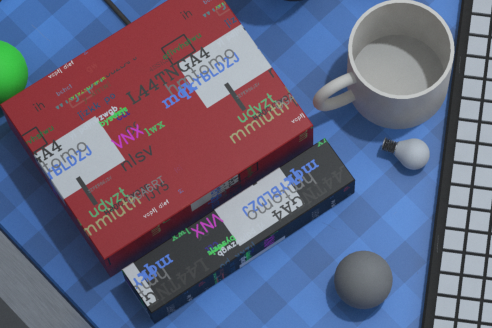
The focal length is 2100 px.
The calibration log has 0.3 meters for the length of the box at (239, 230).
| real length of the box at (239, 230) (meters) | 0.3 |
